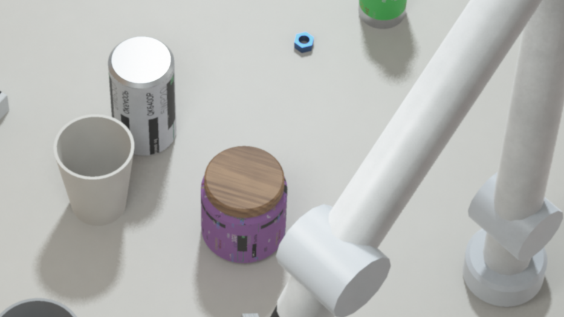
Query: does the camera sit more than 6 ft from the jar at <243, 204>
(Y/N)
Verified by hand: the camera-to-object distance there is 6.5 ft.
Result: Y.
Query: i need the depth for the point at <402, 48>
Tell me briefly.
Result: It's 7.3 ft away.
